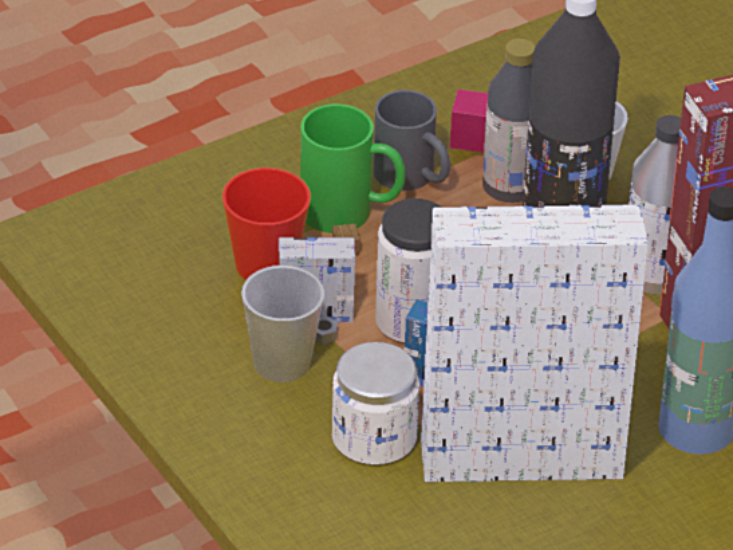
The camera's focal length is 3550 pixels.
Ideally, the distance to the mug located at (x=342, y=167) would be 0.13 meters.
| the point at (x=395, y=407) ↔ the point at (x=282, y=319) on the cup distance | 0.15 meters. |
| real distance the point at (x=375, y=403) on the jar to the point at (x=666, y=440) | 0.31 meters. |
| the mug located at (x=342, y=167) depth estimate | 3.68 meters. |
